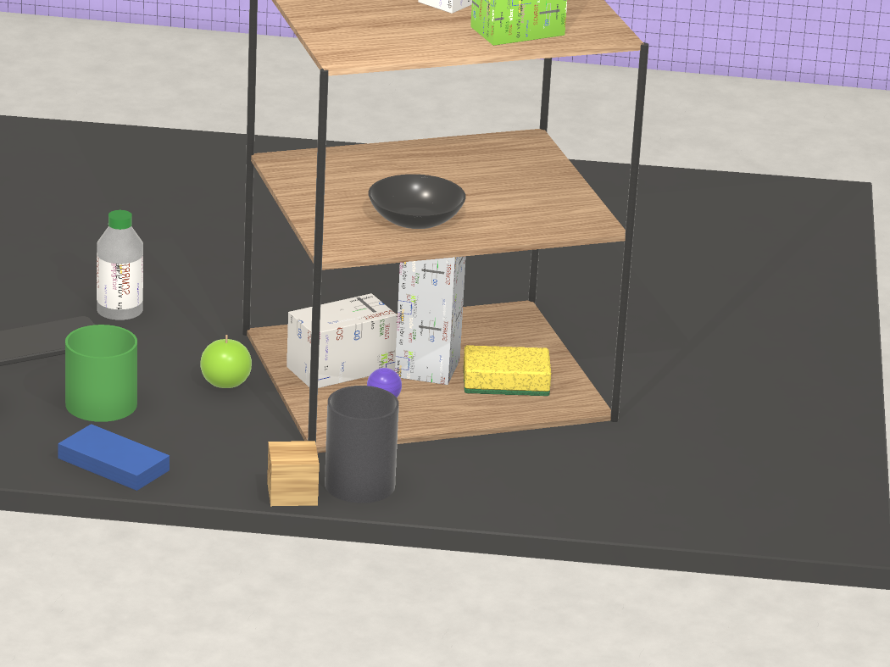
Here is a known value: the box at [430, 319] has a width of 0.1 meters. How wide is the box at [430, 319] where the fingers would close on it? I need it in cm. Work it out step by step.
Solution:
Real size ≈ 10.0 cm (your figure)
So the width is 10.0 cm.
